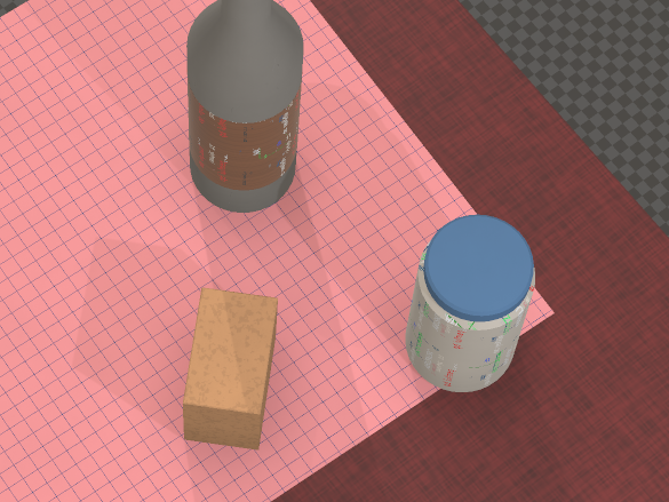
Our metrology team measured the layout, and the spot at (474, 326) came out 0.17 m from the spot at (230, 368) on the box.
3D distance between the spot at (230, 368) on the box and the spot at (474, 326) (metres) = 0.17
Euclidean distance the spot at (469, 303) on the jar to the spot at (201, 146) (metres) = 0.24
